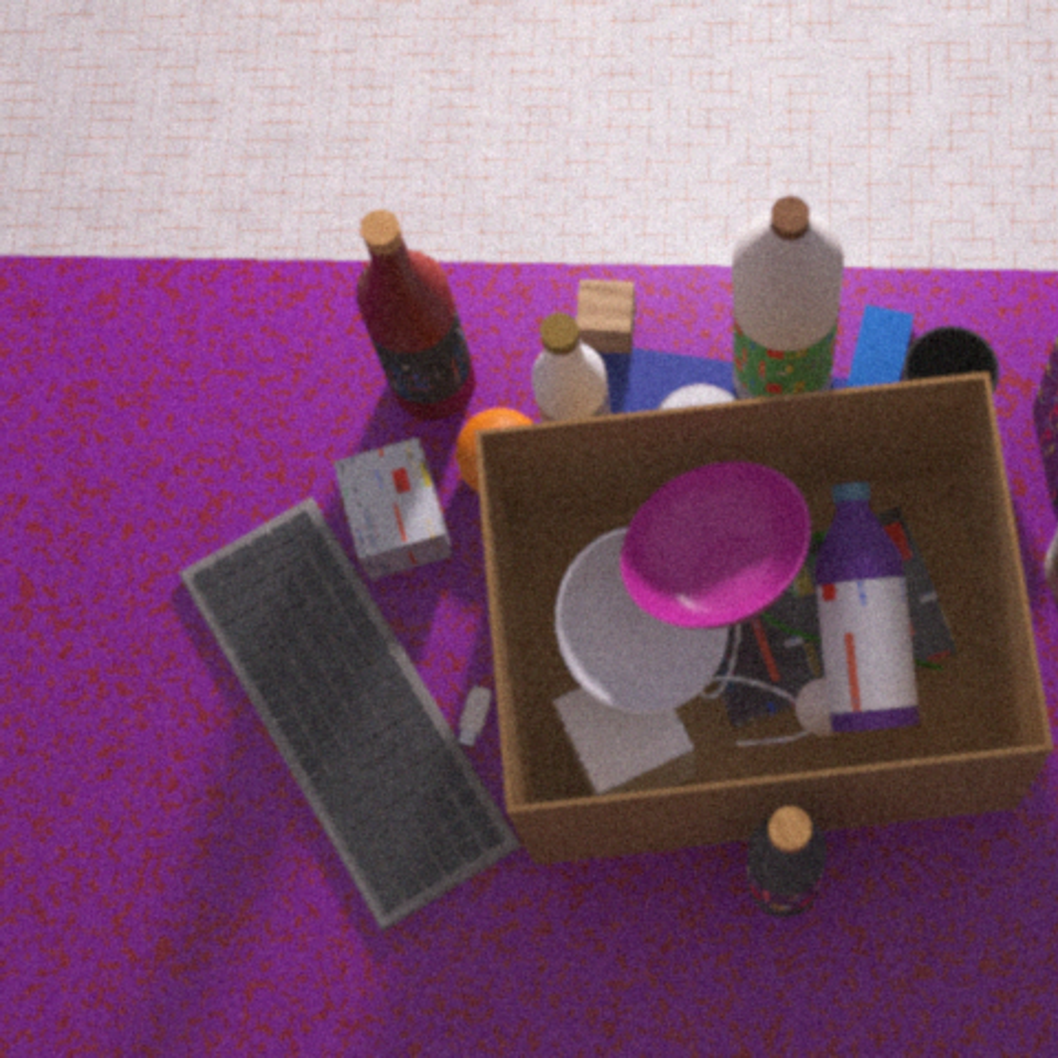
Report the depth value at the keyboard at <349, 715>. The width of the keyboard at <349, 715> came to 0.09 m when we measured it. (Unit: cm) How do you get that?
True span: about 9.0 cm (your figure)
Endpoints: (281, 752), (415, 672)
Span in the image = sqrt((415 - 281)^2 + (752 - 672)^2) = 156 px
Focal length: about 2140 px
Depth = focal length * true span / span in the image = 2140 * 9.0 / 156 = 123.5 cm
